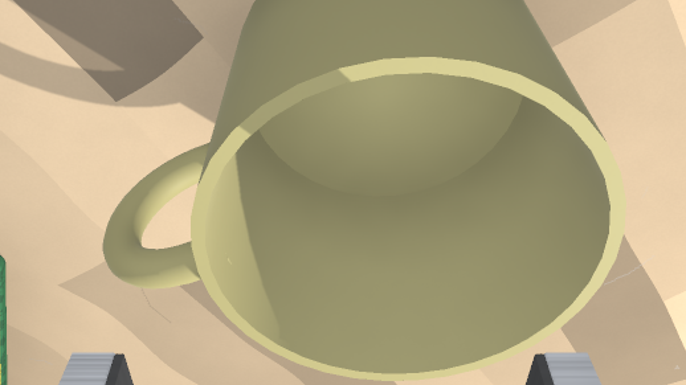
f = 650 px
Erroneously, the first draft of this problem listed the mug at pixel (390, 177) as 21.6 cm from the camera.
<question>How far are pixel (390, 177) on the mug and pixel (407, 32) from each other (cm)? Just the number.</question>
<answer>10.1</answer>
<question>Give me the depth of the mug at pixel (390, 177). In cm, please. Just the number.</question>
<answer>21.5</answer>
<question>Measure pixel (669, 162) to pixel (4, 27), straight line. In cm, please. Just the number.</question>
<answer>21.2</answer>
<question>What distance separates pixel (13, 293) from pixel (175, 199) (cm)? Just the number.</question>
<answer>8.8</answer>
